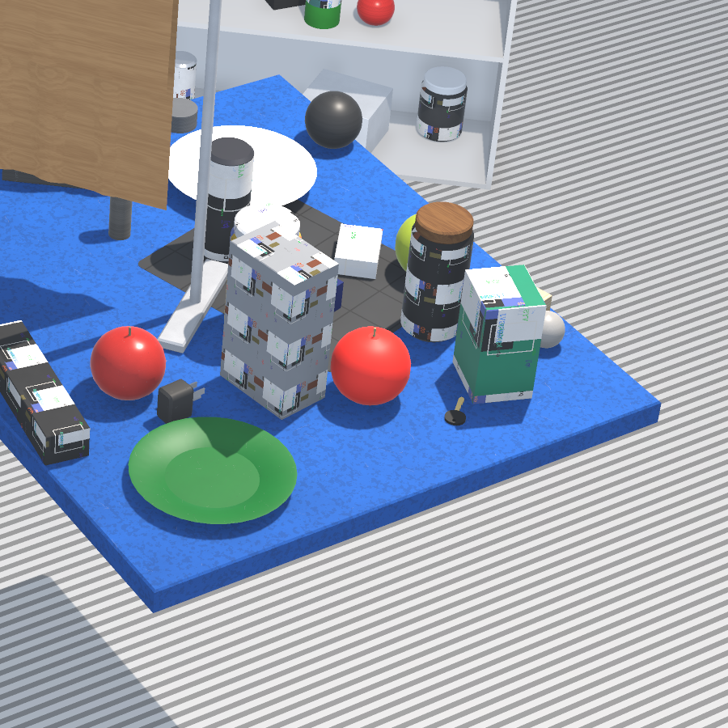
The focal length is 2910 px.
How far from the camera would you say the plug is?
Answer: About 293 centimeters
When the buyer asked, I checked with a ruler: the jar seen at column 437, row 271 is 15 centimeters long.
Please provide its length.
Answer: 15 centimeters
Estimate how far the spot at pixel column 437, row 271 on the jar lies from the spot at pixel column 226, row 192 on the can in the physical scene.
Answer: About 25 centimeters
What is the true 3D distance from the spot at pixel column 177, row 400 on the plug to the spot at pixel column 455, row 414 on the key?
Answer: About 29 centimeters
